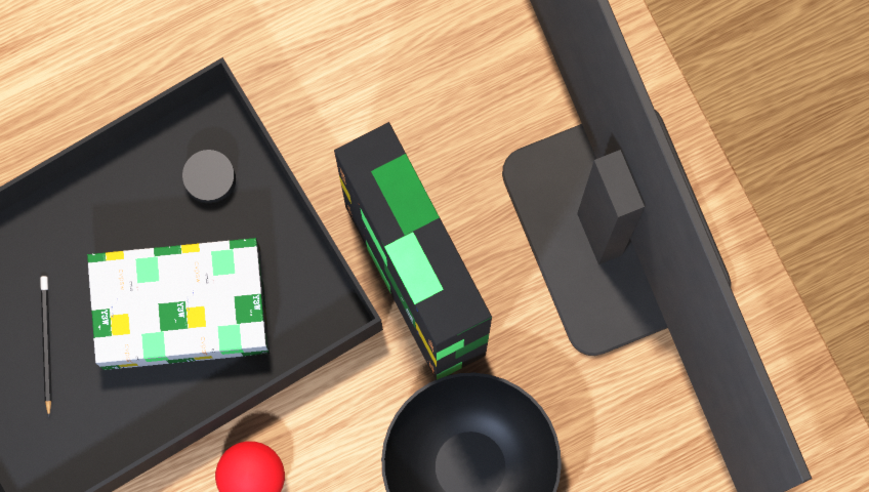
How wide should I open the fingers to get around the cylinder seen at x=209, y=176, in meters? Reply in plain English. 0.05 m wide.
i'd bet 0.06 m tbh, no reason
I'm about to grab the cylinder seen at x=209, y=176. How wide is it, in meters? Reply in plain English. Maybe 0.05 m.
